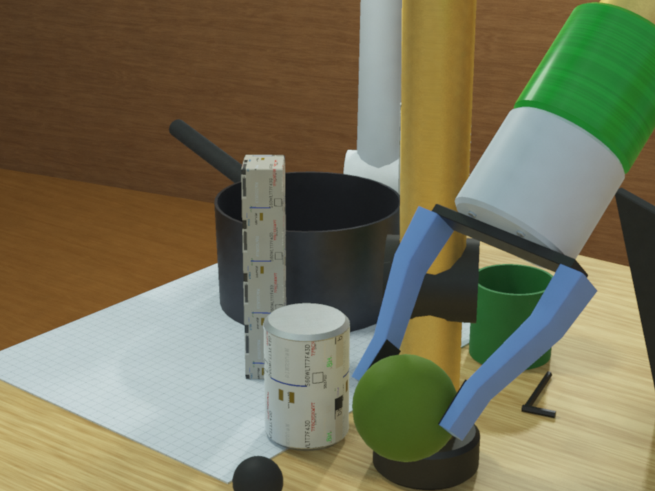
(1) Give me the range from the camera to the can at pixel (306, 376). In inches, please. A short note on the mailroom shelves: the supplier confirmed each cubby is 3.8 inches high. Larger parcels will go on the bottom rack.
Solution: 44.4 inches
